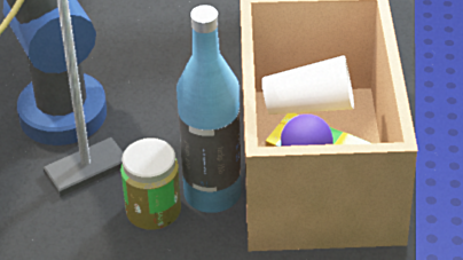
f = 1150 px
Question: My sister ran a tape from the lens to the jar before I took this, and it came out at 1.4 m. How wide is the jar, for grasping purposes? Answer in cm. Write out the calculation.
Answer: Depth ≈ 140.0 cm (your figure)
Opposite edges: (122, 186), (179, 182)
Span in pixels = √((179 - 122)² + (186 - 182)²) = 57 px
Actual span = depth · span in pixels / focal length = 140.0 · 57 / 1150 = 6.9 cm
